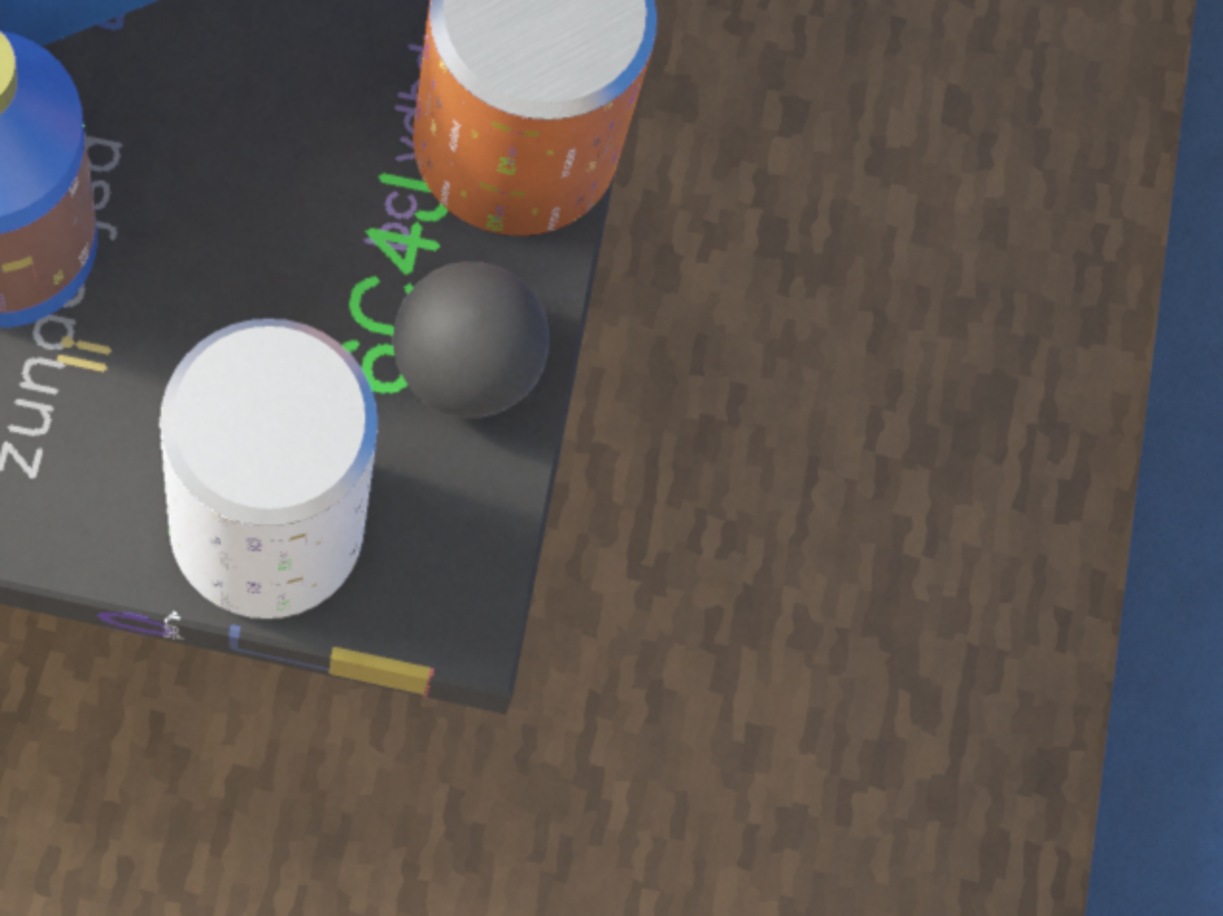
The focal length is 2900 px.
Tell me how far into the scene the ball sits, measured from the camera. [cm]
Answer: 96.2
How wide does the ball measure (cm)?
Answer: 5.2
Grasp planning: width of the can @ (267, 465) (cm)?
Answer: 6.2
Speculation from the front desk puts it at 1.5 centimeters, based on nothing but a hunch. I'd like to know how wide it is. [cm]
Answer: 6.2
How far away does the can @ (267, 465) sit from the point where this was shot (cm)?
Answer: 87.2
